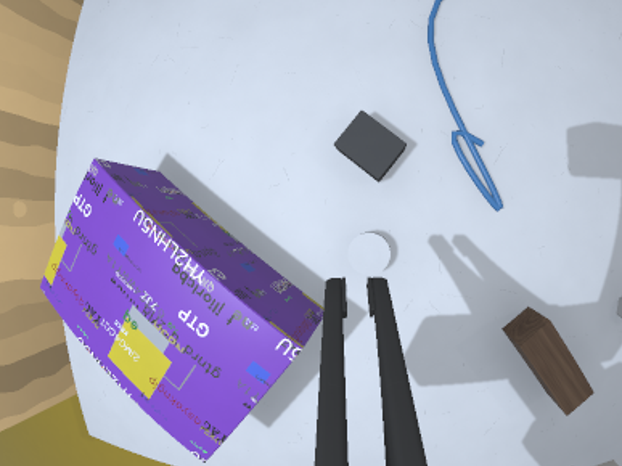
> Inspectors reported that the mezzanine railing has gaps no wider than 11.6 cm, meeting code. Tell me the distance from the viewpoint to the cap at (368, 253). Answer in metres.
~0.269m.
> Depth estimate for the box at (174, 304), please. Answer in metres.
~0.221m.
